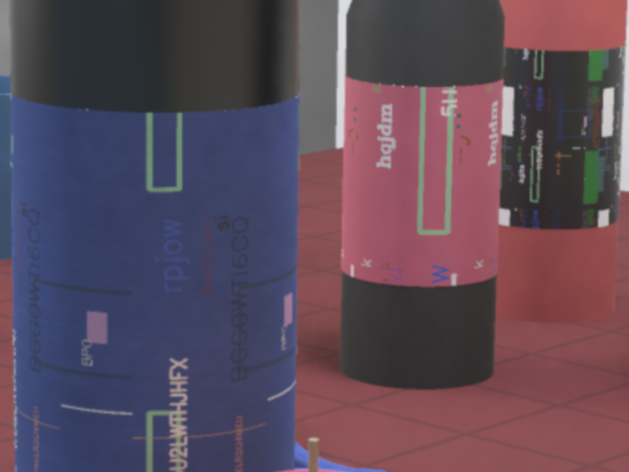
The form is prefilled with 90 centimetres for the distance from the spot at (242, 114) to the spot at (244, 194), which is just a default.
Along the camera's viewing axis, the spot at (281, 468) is 66 centimetres out.
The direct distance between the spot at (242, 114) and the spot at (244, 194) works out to 2 centimetres.
